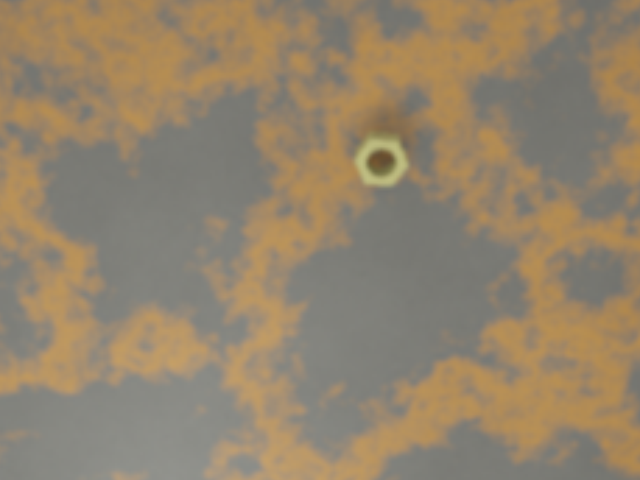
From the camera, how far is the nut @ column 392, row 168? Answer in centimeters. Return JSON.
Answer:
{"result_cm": 31.9}
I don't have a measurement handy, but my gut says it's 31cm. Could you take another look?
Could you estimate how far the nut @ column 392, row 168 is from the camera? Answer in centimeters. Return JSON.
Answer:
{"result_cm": 31.9}
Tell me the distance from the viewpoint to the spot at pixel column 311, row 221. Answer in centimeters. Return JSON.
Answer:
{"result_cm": 33.5}
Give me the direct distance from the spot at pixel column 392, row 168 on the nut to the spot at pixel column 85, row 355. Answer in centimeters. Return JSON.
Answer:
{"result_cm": 14.4}
